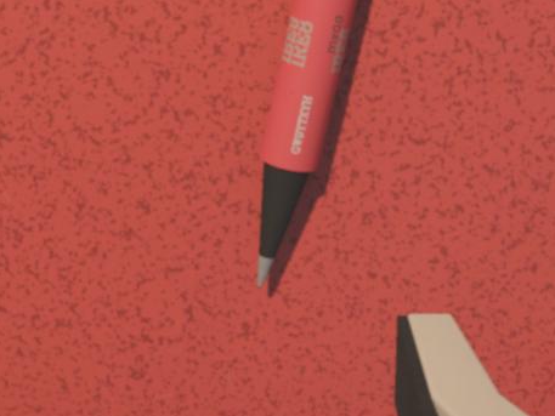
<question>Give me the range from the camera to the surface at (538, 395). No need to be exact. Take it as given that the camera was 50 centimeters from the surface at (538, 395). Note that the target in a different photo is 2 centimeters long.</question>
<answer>50 centimeters</answer>
